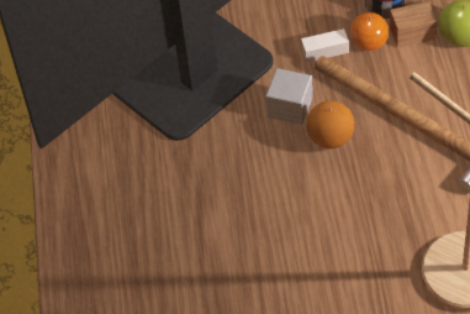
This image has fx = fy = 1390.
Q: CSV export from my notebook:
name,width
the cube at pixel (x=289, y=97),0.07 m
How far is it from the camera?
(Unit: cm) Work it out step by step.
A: True span = 7.0 cm, as given
Edges: (268, 91), (310, 101)
Span in pixels = √((310 - 268)² + (101 - 91)²) = 43 px
Depth = focal length · true span / span in pixels = 1390 · 7.0 / 43 = 226.3 cm
